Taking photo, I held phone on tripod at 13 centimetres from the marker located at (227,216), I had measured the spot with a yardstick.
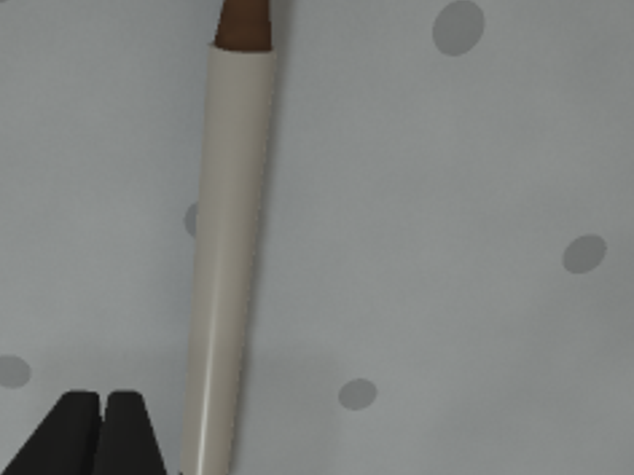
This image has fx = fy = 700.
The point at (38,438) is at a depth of 6 centimetres.
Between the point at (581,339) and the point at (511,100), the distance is 6 centimetres.
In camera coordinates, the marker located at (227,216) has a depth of 13 centimetres.
